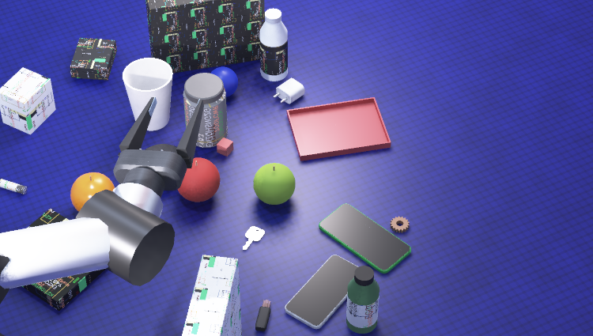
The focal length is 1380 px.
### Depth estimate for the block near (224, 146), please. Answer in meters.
2.45 m

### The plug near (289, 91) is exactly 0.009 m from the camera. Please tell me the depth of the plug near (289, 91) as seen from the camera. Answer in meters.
It looks closer to 2.54 m, so I'd double-check that 0.009 m.

